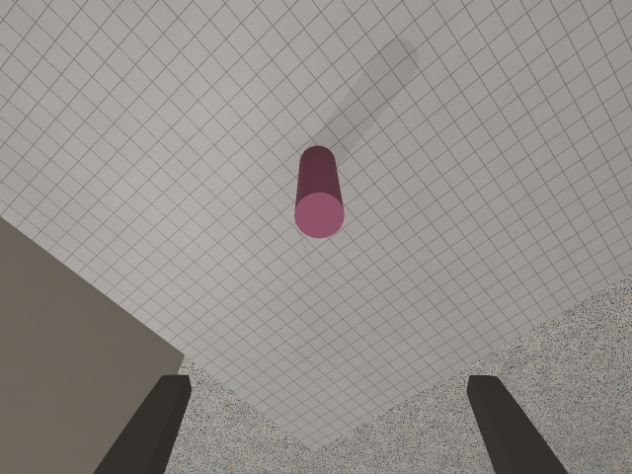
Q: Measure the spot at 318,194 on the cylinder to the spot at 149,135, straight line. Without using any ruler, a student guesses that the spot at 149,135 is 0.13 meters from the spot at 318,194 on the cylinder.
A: 0.122 meters
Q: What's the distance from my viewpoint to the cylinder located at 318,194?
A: 0.166 meters
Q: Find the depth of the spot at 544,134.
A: 0.231 meters
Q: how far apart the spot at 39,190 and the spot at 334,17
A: 0.199 meters
